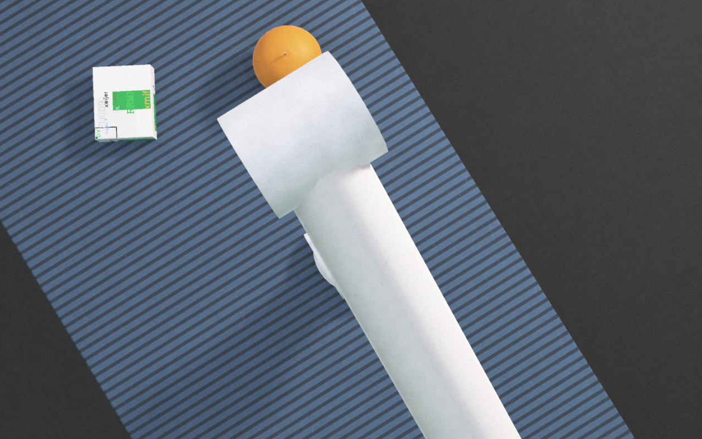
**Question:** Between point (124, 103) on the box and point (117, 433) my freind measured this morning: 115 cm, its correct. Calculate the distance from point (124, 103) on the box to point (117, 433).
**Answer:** 115 cm

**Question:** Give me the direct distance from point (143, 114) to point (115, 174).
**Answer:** 11 cm

